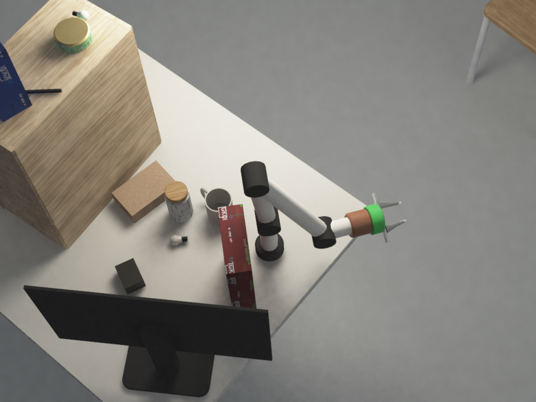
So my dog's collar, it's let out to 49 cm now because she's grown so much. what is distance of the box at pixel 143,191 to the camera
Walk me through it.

Real size ≈ 15.8 cm
Opposite edges: (122, 208), (168, 174)
Size in the image = √((168 − 122)² + (208 − 174)²) = 57 px
Focal length ≈ 900 px
Distance = focal length × real size ÷ size in the image = 900 × 15.8 ÷ 57 = 249.5 cm
